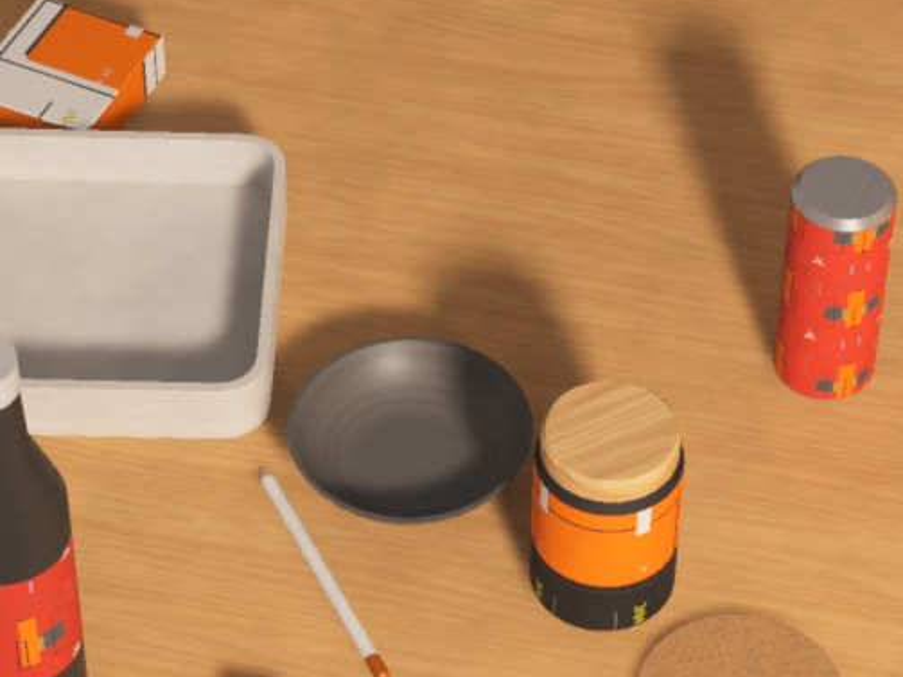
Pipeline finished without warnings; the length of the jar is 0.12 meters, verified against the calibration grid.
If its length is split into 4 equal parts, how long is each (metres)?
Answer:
0.03 meters
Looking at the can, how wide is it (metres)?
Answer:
0.05 meters
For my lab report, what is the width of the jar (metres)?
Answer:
0.07 meters
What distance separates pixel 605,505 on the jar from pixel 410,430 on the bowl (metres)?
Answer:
0.17 meters
